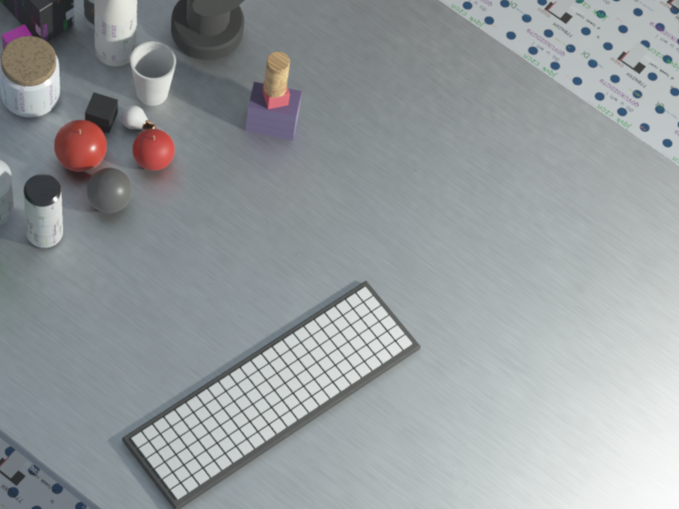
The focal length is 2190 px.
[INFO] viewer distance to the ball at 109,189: 3.18 metres
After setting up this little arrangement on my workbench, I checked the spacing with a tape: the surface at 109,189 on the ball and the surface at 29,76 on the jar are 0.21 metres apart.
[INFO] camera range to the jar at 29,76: 3.23 metres
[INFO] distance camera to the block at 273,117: 3.29 metres
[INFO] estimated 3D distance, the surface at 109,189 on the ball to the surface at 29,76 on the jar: 0.21 metres
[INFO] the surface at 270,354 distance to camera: 3.15 metres
